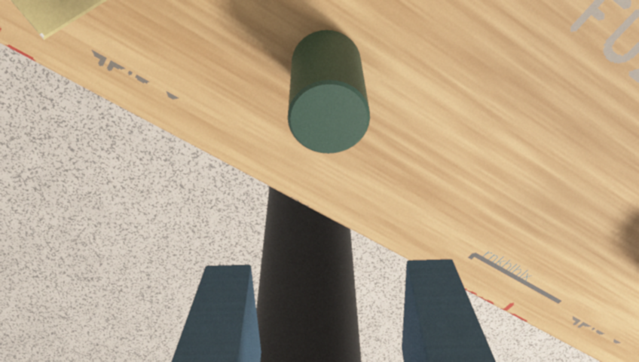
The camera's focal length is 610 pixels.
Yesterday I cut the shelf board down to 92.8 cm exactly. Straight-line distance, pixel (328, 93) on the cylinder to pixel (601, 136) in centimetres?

13.6 cm

